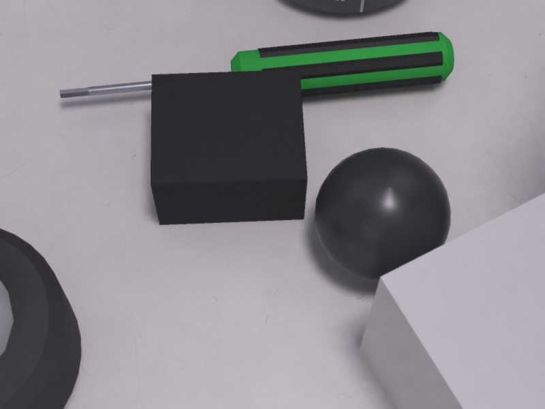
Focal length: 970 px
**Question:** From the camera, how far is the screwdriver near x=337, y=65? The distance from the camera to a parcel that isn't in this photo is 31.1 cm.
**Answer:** approx. 33.5 cm

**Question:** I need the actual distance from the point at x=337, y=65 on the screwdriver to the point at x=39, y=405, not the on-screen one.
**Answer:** approx. 15 cm

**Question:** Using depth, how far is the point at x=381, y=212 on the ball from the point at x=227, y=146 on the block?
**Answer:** approx. 5.5 cm

